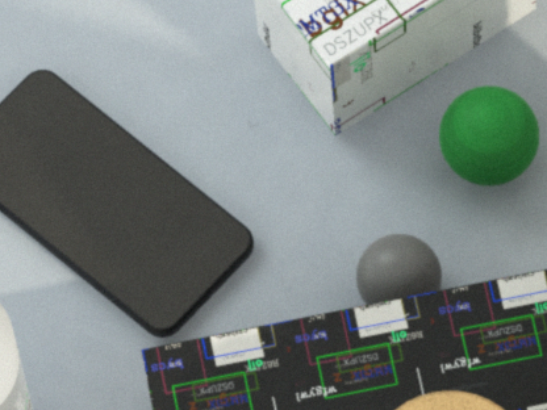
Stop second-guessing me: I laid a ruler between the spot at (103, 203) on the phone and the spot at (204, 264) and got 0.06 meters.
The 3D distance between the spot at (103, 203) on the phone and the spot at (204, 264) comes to 0.06 meters.
